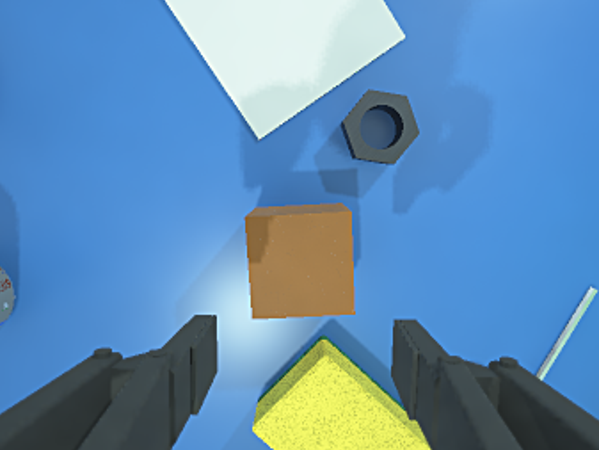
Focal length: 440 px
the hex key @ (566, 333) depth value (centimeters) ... 28.2
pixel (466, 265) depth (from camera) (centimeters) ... 28.1
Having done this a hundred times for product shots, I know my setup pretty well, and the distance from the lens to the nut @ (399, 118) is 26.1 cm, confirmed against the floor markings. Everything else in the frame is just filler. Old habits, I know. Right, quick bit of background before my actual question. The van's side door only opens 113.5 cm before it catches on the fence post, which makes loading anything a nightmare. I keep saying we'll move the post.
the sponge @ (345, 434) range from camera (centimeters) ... 26.4
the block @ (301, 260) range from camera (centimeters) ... 23.1
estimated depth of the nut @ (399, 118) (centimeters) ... 26.1
